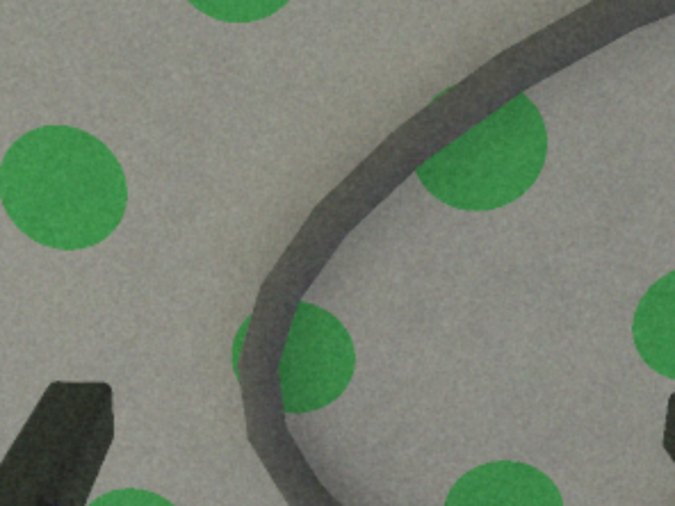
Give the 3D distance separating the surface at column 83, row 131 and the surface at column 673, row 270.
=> About 3.7 inches, straight-line.
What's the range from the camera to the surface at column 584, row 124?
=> I'd say 5.3 inches.
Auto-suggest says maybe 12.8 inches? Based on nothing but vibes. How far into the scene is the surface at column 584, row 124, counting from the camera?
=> Looks like 5.3 inches.
